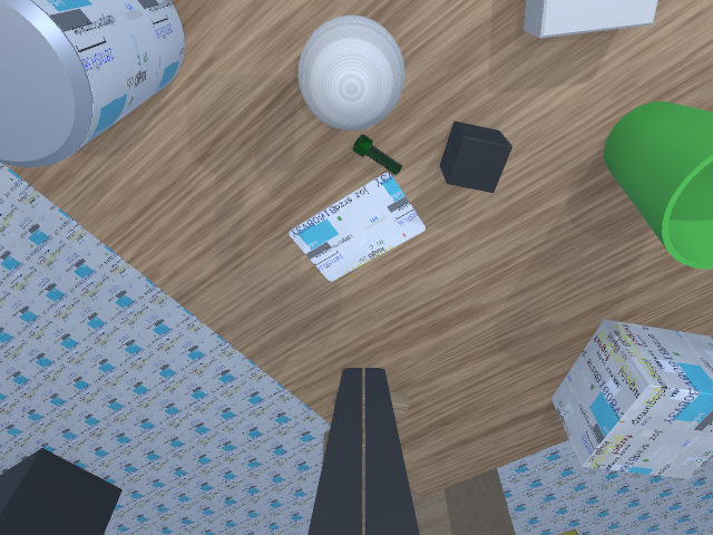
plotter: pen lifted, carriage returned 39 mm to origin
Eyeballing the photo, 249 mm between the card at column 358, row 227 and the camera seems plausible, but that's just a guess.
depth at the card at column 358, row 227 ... 332 mm
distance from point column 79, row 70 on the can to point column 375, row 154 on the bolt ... 171 mm
